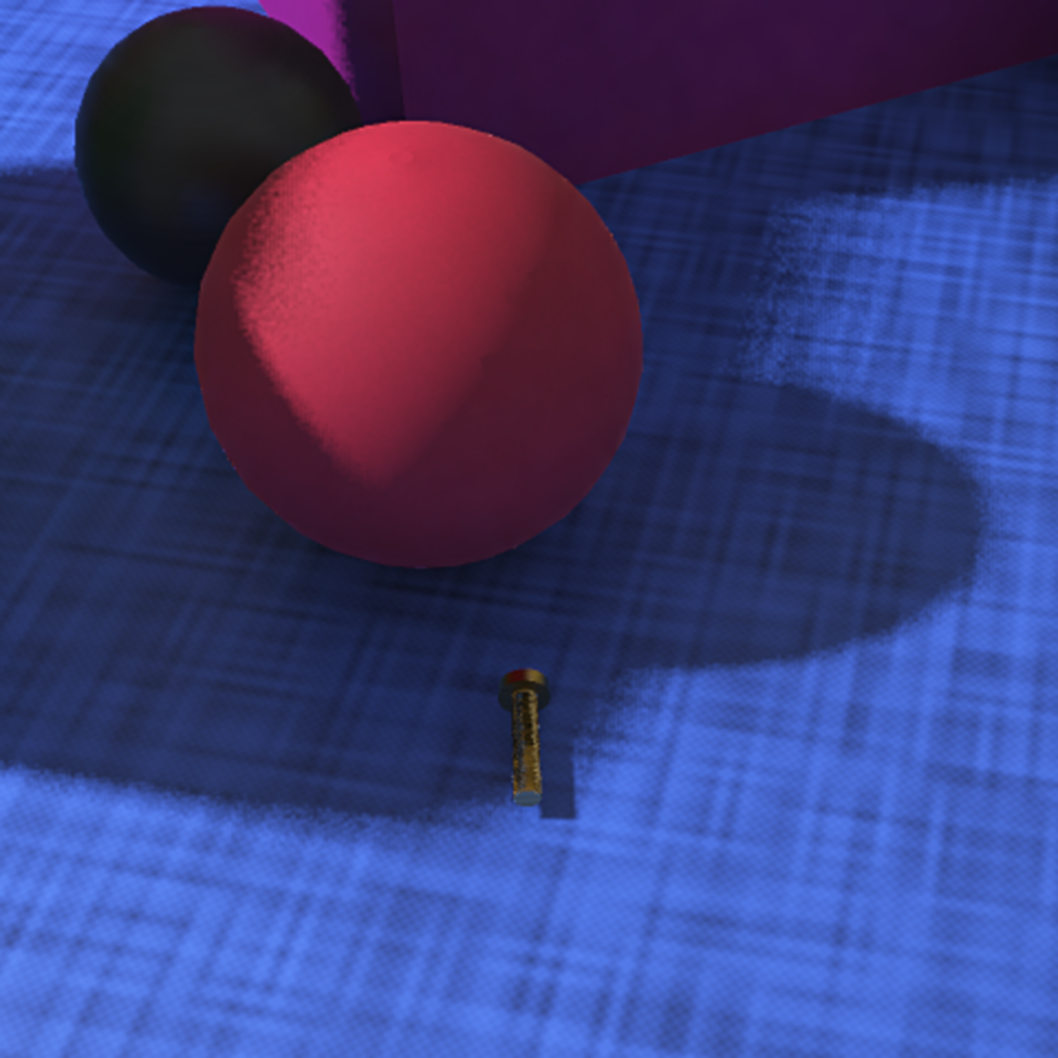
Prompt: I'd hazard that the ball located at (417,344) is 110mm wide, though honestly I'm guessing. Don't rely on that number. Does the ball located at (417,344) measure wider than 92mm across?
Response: nope

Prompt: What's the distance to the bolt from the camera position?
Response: 274mm

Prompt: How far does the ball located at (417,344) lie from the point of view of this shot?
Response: 259mm

